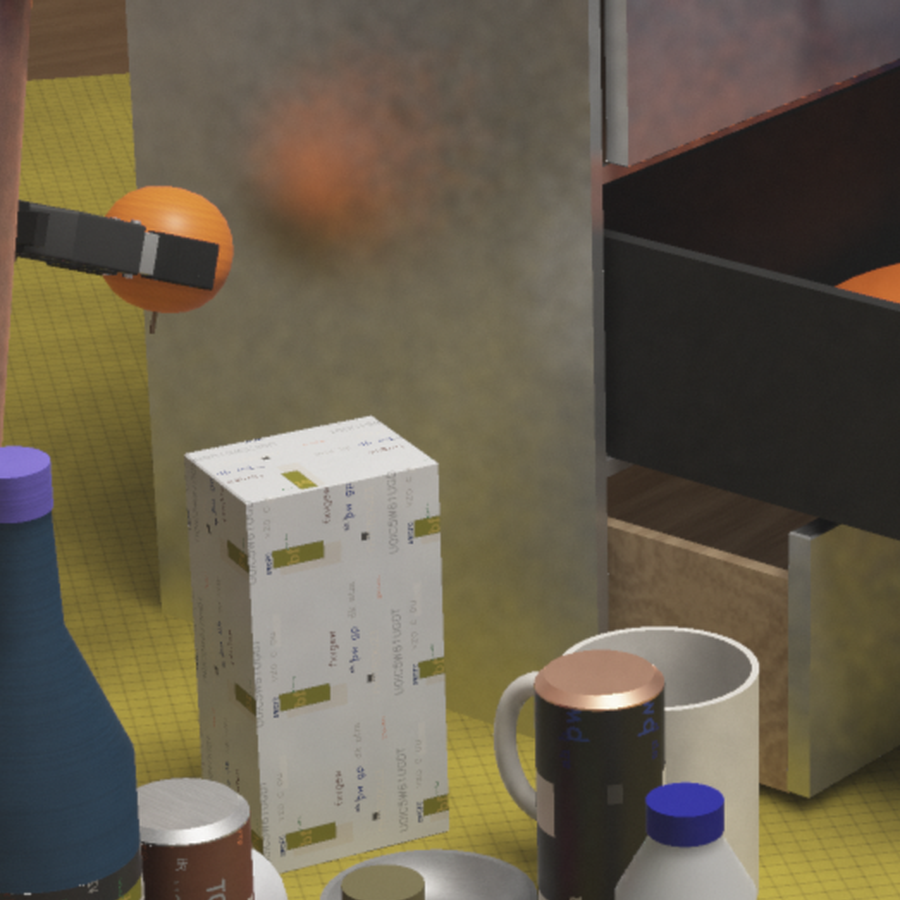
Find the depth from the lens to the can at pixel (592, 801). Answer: I'd say 1.8 metres.
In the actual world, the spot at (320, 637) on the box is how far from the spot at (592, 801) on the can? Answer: I'd say 0.17 metres.
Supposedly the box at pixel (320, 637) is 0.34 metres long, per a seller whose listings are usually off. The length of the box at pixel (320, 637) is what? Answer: Probably 0.19 metres.
